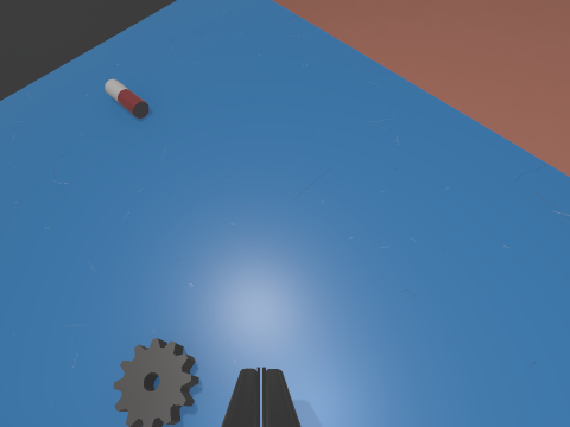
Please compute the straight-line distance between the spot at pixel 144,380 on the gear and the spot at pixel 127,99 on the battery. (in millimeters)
About 208 millimeters apart.

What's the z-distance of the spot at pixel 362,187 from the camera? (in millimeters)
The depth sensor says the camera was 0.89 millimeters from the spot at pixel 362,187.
That 0.89 millimeters doesn't fit this picture. I'd estimate 206 millimeters.

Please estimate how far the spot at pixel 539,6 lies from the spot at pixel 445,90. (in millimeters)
599 millimeters

